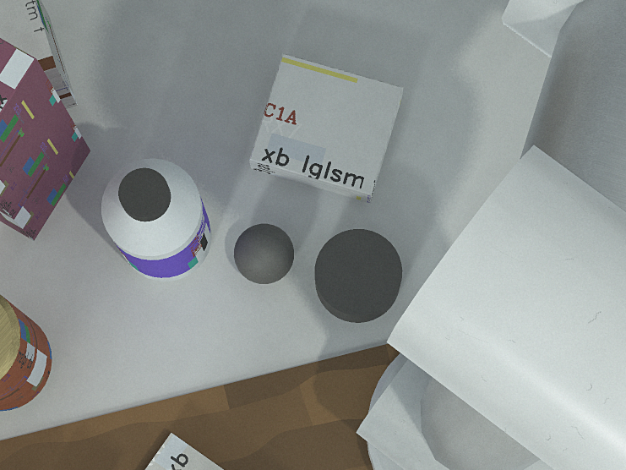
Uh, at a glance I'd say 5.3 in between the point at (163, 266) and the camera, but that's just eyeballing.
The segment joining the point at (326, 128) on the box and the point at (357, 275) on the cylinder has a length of 4 in.
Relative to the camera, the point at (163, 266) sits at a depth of 41.7 in.
